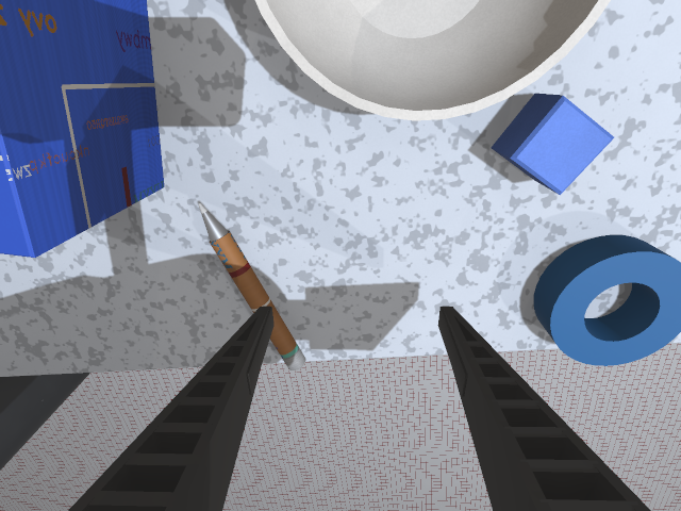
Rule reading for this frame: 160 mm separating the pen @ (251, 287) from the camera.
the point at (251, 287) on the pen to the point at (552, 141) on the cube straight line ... 124 mm
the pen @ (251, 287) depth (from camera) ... 160 mm
